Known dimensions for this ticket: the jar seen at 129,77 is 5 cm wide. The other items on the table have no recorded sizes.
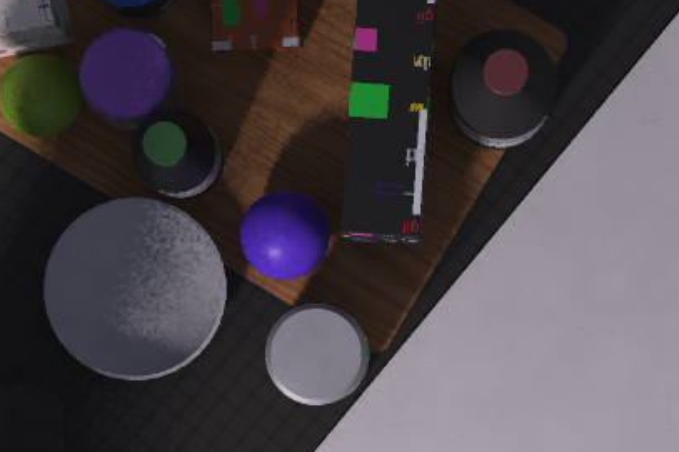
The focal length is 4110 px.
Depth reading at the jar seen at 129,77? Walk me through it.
Physical size ≈ 5.0 cm, as given
Opposite edges: (85, 99), (170, 53)
Size in pixels = √((170 − 85)² + (99 − 53)²) = 97 px
Distance from the camera = focal length × physical size / size in pixels = 4110 × 5.0 / 97 = 211.9 cm
